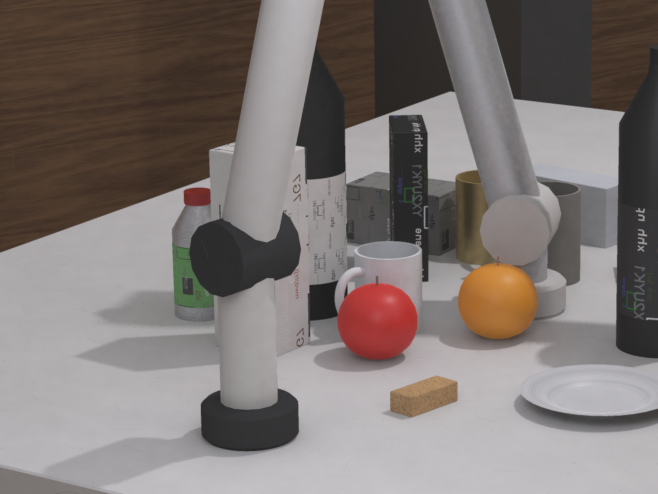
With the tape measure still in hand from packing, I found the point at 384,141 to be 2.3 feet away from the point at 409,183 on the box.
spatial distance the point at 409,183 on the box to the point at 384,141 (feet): 2.3
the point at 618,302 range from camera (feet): 8.3
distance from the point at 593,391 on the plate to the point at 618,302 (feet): 0.5
